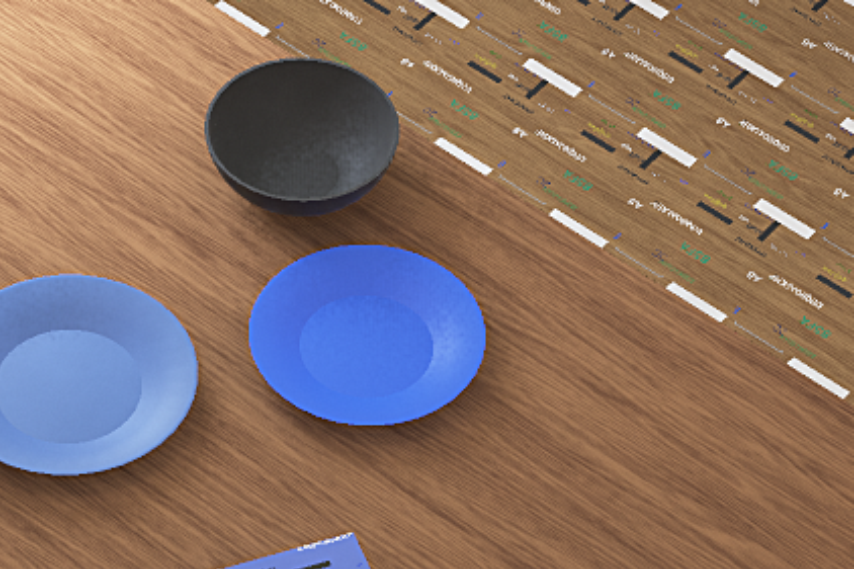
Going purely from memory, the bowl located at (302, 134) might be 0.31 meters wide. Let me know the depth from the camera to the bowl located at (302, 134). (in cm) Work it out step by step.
Real size: about 15.5 cm
Opposite edges: (205, 136), (397, 136)
Size in the image = 397 - 205 = 192 px
Focal length: about 4300 px
Depth = focal length * real size / size in the image = 4300 * 15.5 / 192 = 347.1 cm
